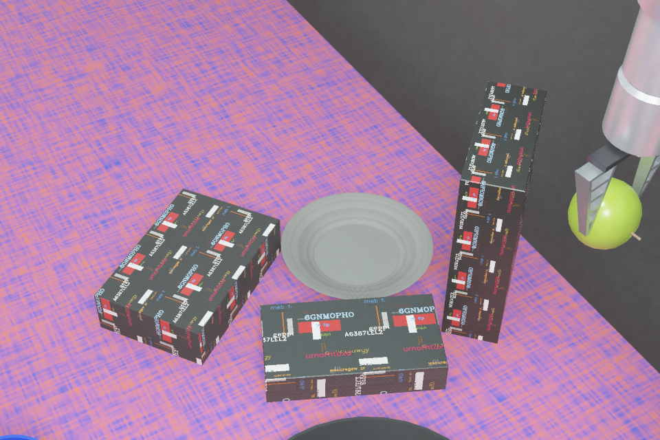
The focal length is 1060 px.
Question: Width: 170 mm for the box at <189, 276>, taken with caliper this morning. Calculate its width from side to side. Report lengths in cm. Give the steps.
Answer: Real size = 17.0 cm (given)
Answer: 17.0 cm
